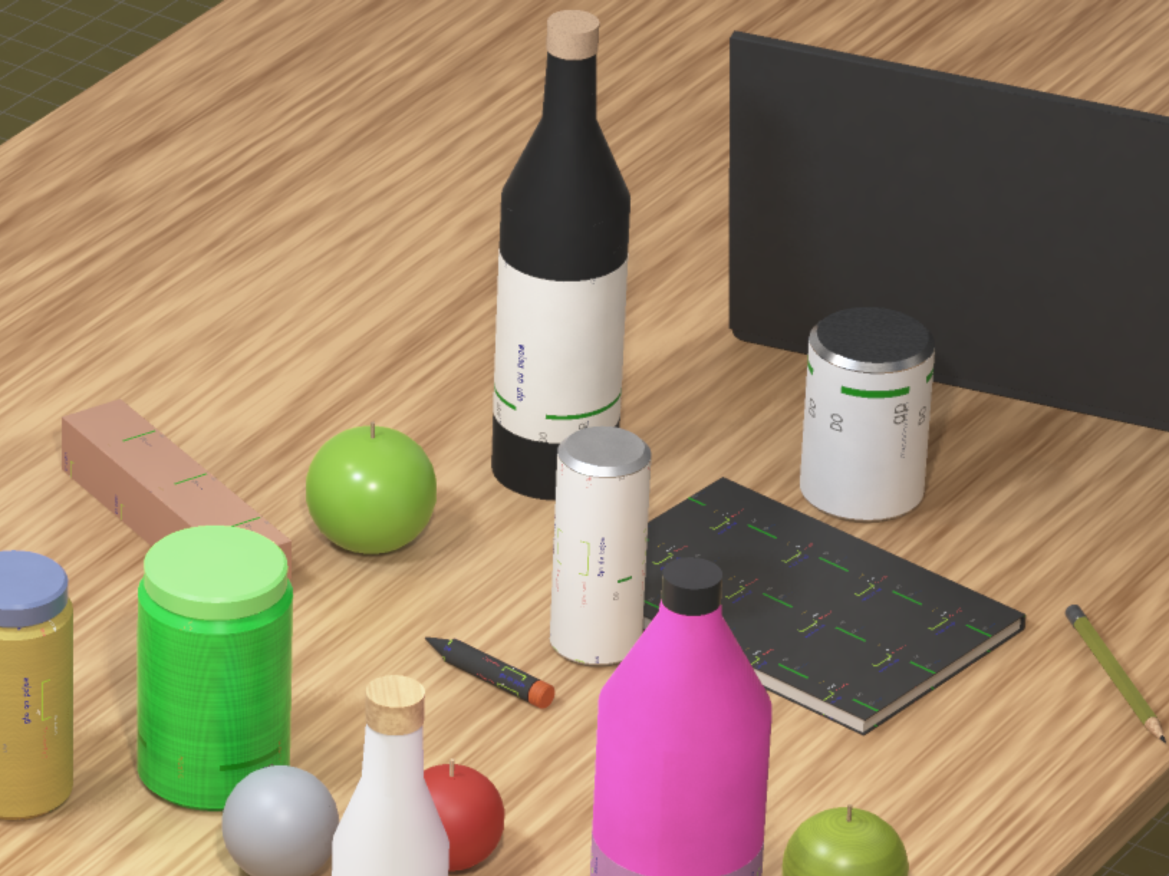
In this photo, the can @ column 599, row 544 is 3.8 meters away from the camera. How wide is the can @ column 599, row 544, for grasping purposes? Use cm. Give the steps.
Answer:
Distance from the camera ≈ 380.0 cm (given)
Endpoints: (554, 544), (645, 549)
Apparent size = √((645 - 554)² + (549 - 544)²) = 91 px
Focal length ≈ 6760 px
True size = distance from the camera × apparent size / focal length = 380.0 × 91 / 6760 = 5.1 cm
